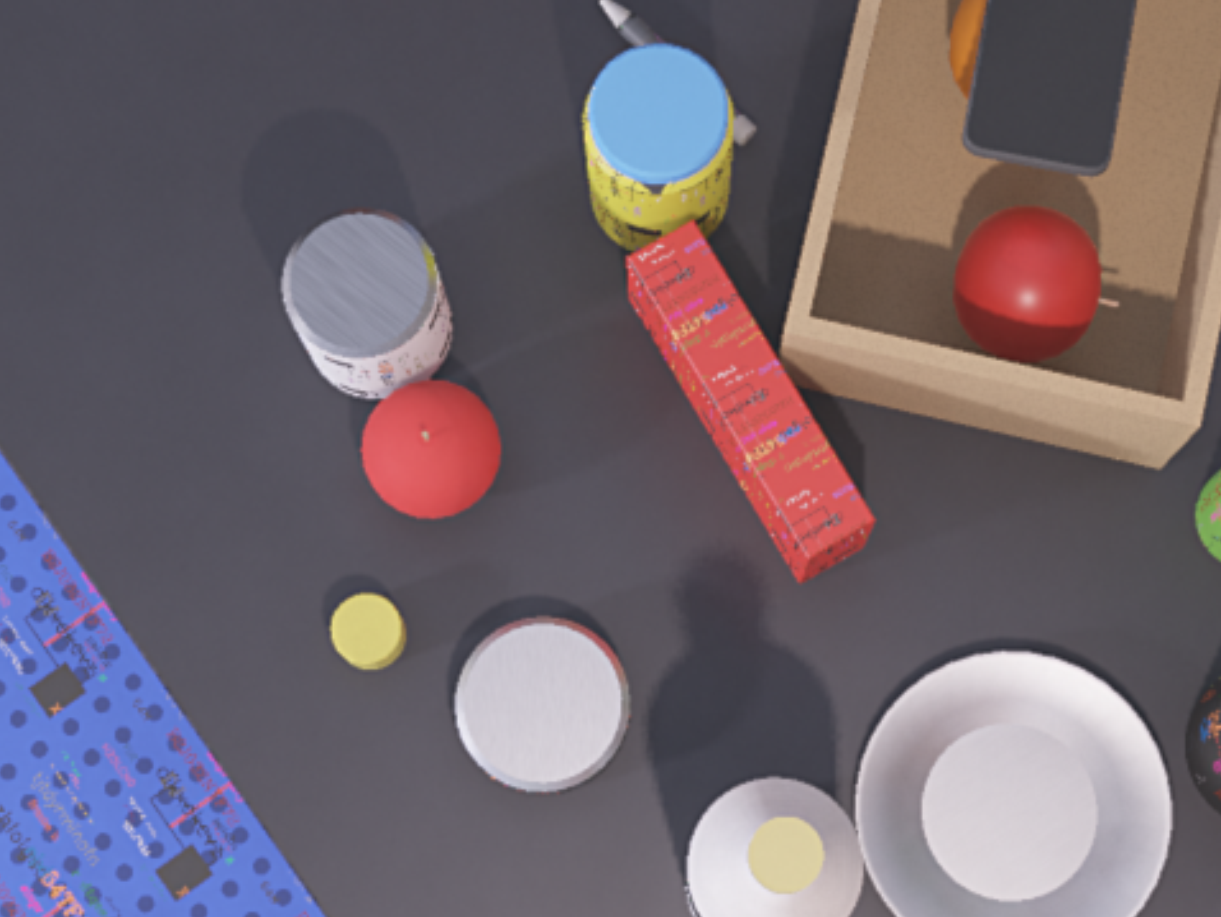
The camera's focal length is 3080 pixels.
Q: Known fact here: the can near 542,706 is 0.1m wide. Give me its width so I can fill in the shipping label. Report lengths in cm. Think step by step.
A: True size = 10.0 cm (your figure)
There's nothing to calculate: the width is 10.0 cm.
